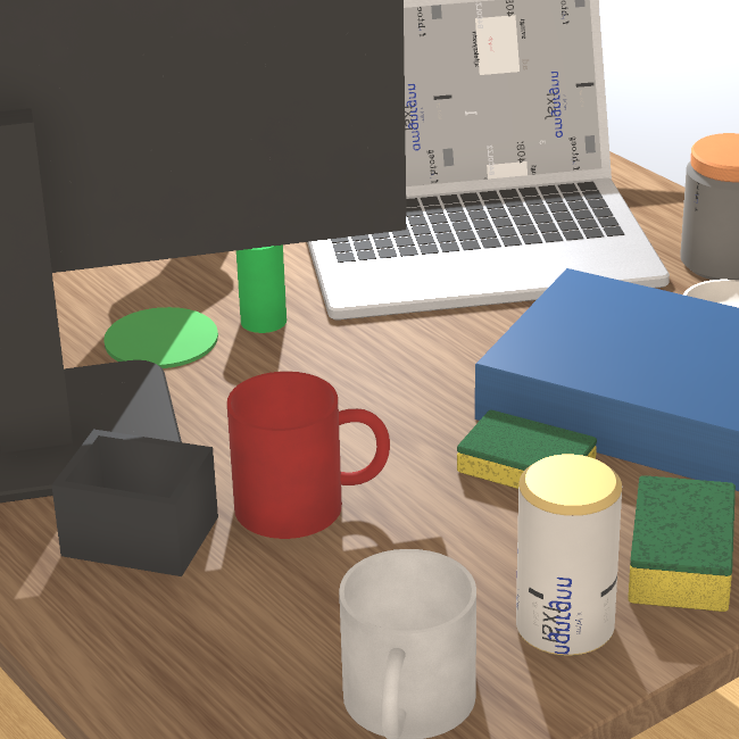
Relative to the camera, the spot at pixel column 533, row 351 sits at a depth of 153 cm.
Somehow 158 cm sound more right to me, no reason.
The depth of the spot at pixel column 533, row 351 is 153 cm.
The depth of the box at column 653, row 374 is 150 cm.
